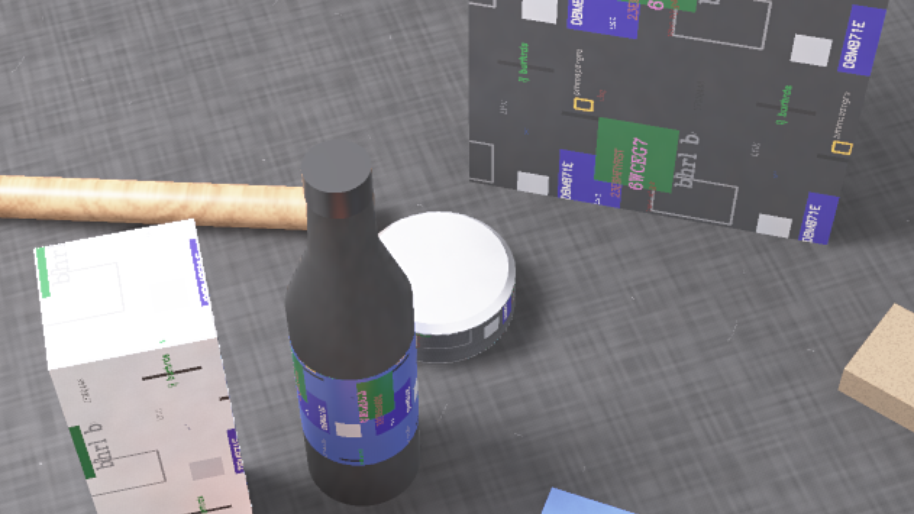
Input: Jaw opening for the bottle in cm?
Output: 5.7
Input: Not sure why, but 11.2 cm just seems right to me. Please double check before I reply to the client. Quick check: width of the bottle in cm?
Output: 5.7
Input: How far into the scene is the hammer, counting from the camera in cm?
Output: 102.7
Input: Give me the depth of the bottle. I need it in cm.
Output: 80.8
